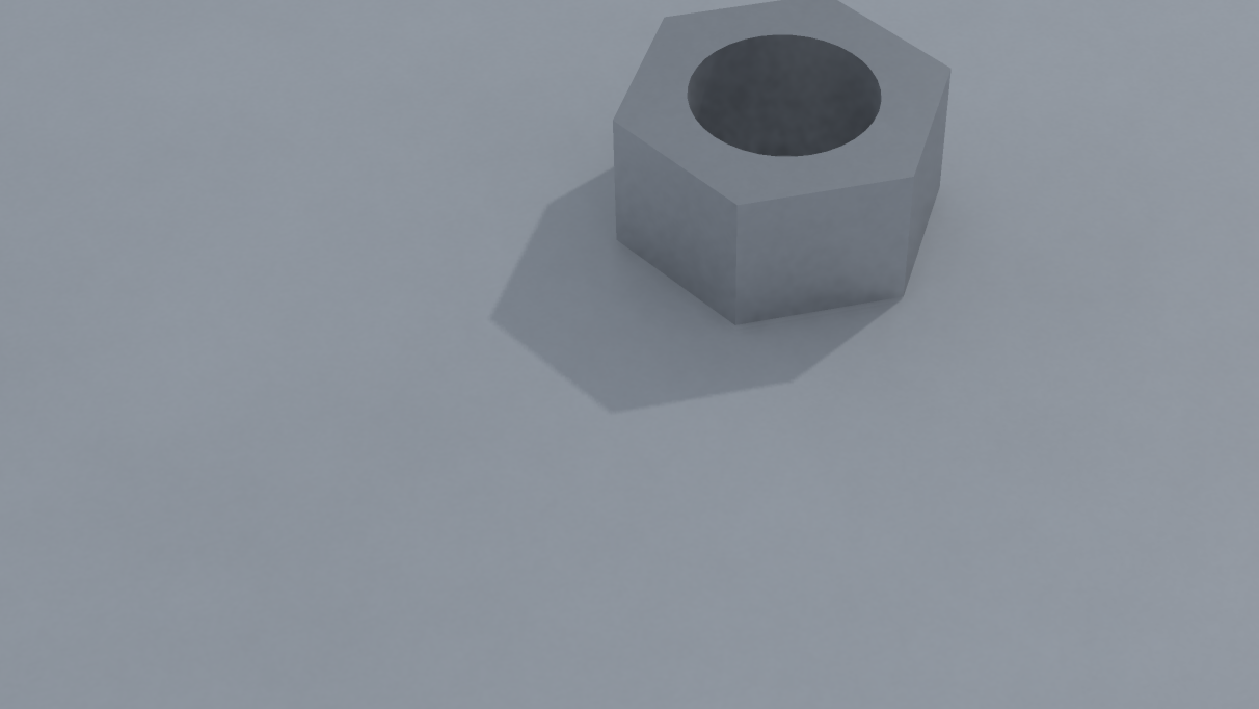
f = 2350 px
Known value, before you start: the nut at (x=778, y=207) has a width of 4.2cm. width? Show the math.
Physical size ≈ 4.2 cm, as given
Answer: 4.2 cm
